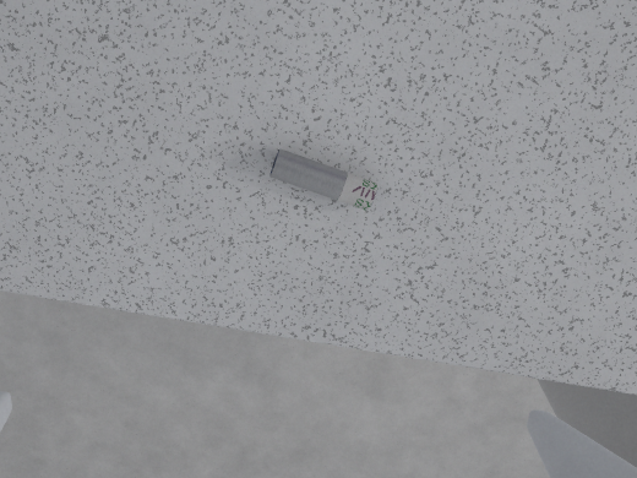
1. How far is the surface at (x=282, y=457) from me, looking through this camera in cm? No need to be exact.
124
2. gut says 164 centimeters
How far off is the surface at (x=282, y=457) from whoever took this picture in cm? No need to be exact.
124
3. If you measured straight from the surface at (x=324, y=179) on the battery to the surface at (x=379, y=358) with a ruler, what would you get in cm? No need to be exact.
87
